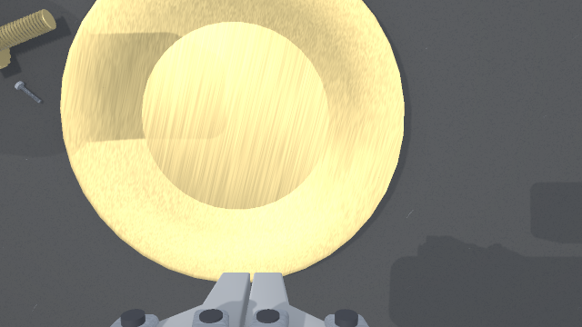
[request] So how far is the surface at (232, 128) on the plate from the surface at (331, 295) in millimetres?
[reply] 166
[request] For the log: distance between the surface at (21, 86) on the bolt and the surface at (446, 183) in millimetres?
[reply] 352
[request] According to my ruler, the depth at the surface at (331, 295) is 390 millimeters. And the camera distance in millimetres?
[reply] 390
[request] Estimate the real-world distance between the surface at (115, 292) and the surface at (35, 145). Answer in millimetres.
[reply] 141
